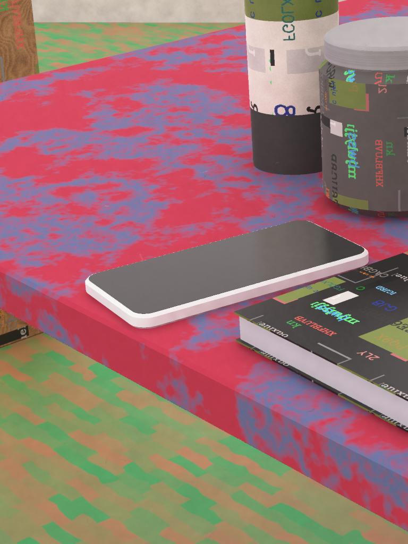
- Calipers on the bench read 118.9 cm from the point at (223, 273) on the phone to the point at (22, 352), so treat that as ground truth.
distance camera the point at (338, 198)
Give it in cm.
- About 61.9 cm.
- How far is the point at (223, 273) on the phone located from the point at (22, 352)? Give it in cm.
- 118.9 cm.
